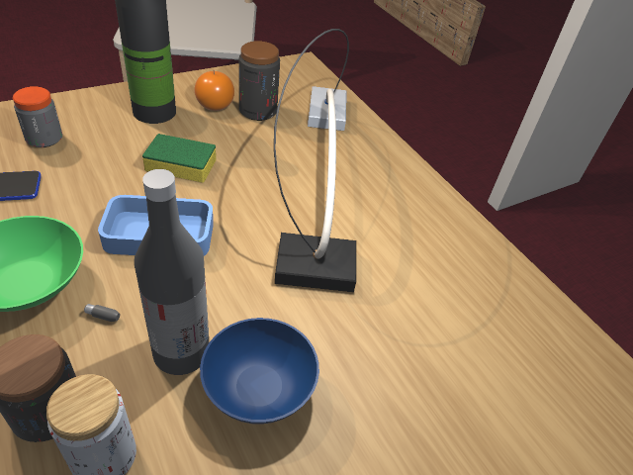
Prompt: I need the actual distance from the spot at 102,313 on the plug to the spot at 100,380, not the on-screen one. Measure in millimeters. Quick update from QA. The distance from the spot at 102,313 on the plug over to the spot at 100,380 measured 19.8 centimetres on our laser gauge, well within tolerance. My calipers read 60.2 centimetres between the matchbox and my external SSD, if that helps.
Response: Straight-line distance, the spot at 102,313 on the plug to the spot at 100,380: 198 mm.

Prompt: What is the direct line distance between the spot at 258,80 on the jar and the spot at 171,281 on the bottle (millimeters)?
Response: The direct distance between the spot at 258,80 on the jar and the spot at 171,281 on the bottle works out to 577 mm.

